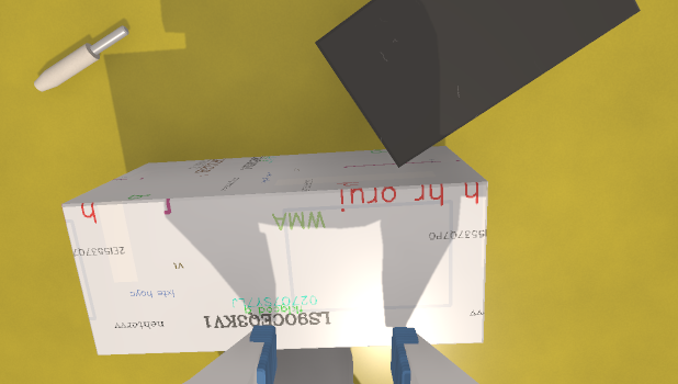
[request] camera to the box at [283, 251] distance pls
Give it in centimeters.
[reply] approx. 14.6 centimeters
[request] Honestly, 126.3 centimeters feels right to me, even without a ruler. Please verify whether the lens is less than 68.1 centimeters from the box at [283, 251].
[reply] yes
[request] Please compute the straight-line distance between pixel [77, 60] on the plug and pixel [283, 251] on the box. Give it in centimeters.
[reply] approx. 12.7 centimeters
